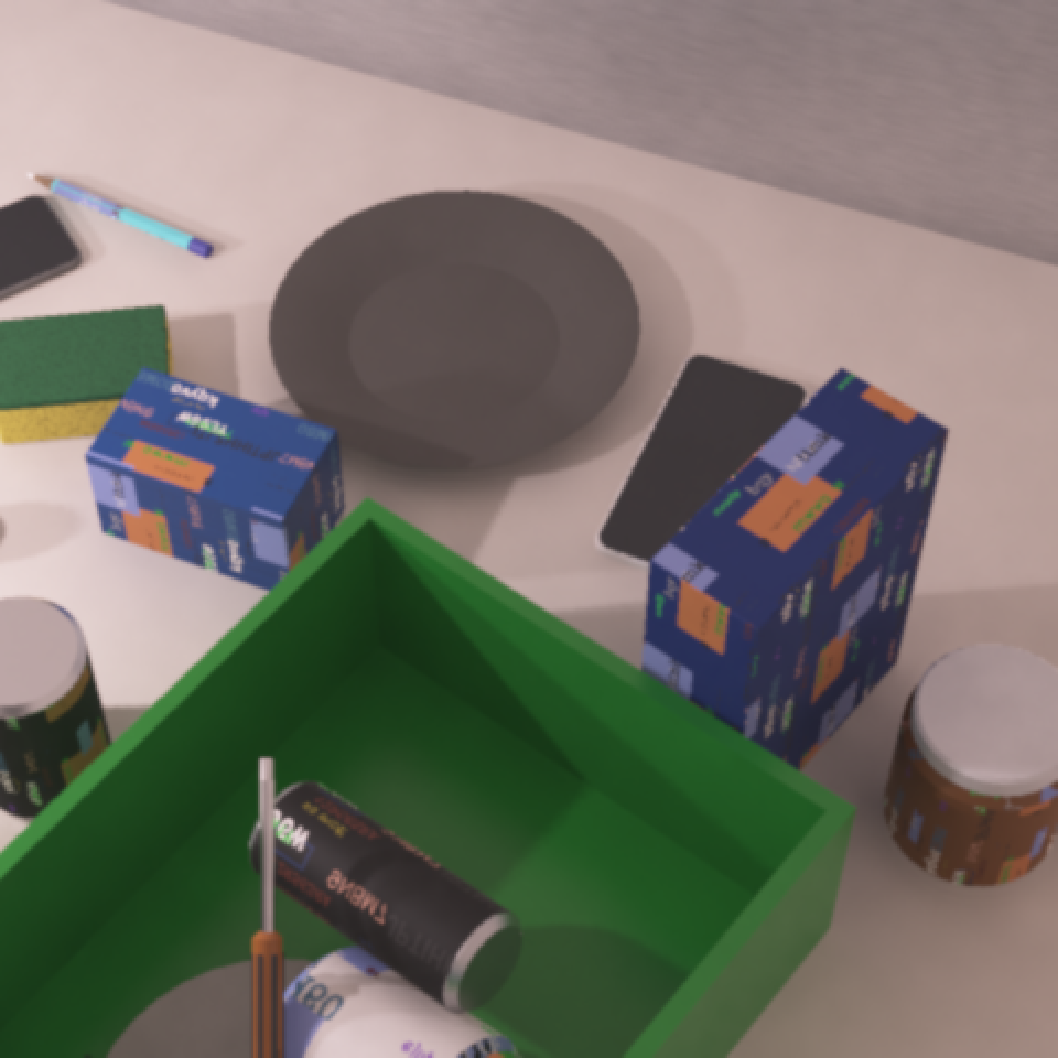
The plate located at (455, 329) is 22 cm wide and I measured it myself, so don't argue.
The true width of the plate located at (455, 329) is 22 cm.
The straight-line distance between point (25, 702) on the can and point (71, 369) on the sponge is 29 cm.
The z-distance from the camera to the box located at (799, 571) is 110 cm.
